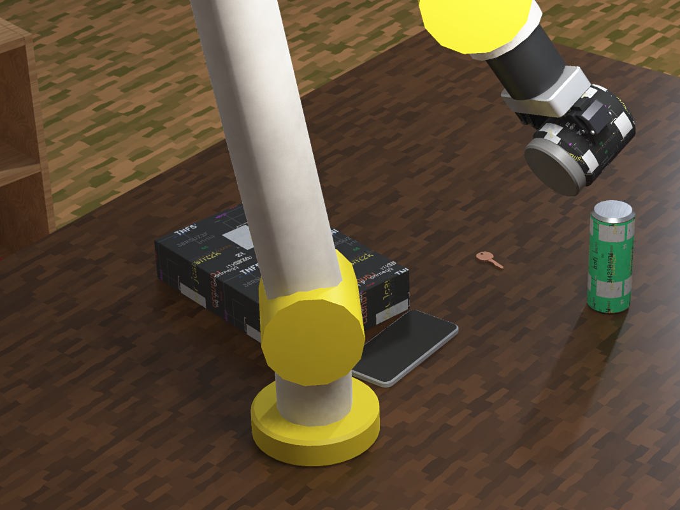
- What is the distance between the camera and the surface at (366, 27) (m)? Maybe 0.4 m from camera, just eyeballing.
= 5.41
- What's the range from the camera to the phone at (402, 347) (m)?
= 2.23
